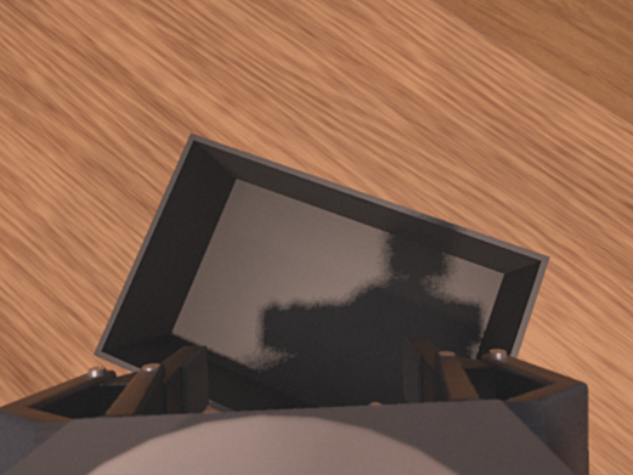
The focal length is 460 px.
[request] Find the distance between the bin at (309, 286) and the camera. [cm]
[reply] 32.3
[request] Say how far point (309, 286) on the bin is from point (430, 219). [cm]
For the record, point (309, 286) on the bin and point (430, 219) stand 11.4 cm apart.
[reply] 11.4
